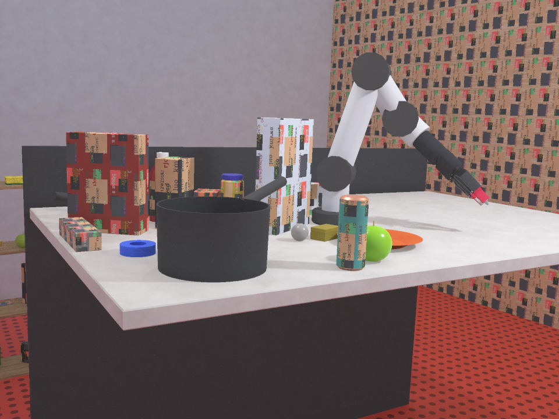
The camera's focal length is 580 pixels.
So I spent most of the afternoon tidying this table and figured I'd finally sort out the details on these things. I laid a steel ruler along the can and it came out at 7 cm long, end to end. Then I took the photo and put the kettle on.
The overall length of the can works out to 7 cm.
